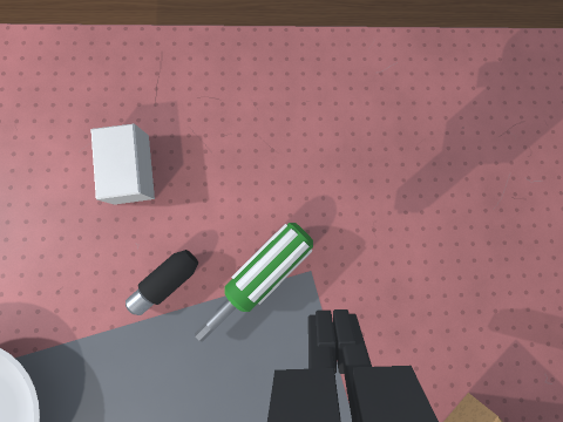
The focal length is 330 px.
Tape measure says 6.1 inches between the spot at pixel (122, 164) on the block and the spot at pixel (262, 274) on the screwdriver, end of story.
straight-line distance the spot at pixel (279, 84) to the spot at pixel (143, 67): 5.4 inches
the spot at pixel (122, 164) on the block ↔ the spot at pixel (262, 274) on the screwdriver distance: 6.1 inches
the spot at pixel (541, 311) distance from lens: 11.7 inches
